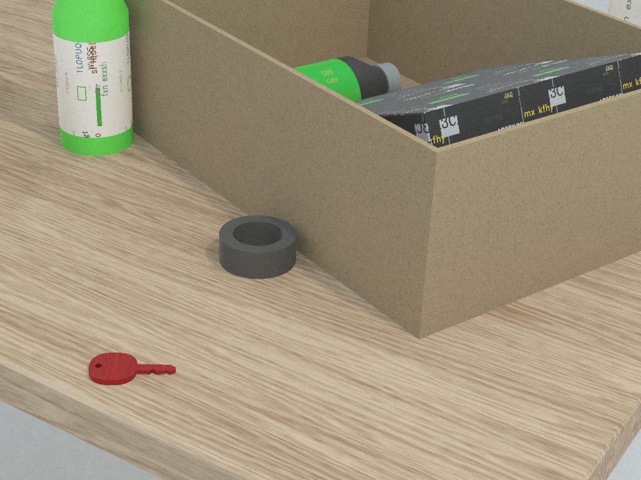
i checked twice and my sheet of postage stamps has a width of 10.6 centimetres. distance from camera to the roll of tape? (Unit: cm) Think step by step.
Physical size ≈ 4.8 cm
Endpoints: (219, 247), (295, 247)
Size in the image = 295 - 219 = 76 px
Focal length ≈ 1210 px
Distance from the camera = focal length · physical size / size in the image = 1210 · 4.8 / 76 = 76.4 cm
